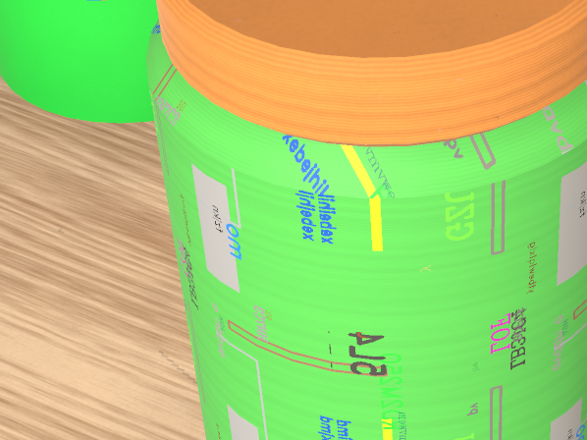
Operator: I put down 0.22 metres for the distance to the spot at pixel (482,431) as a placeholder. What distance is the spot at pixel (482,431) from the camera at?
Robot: ~0.263 metres
